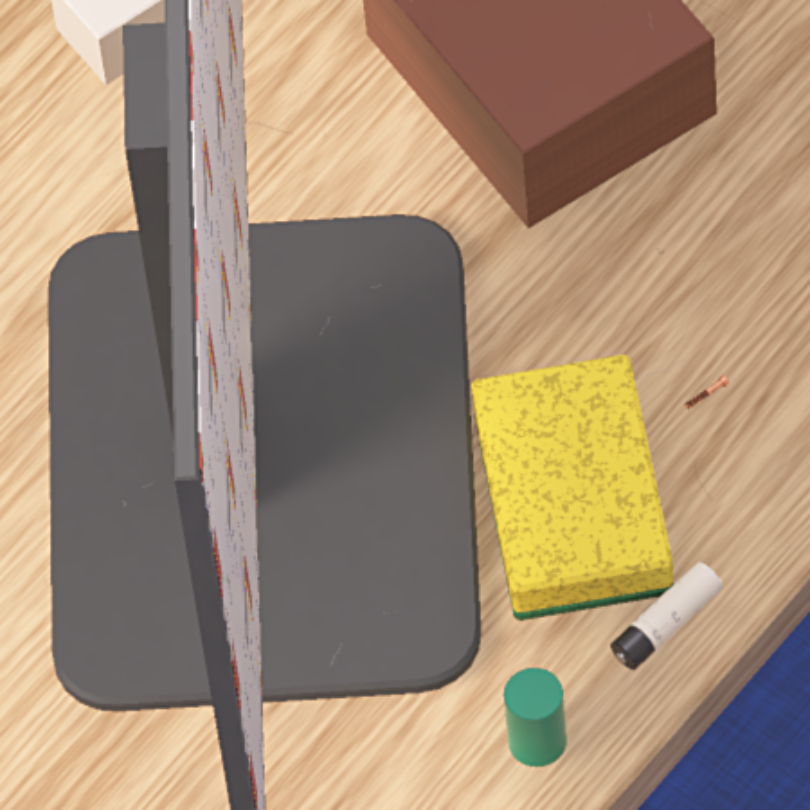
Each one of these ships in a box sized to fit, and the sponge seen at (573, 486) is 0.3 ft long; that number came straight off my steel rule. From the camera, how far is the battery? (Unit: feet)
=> approx. 8.1 ft
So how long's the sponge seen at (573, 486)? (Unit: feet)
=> 0.3 ft
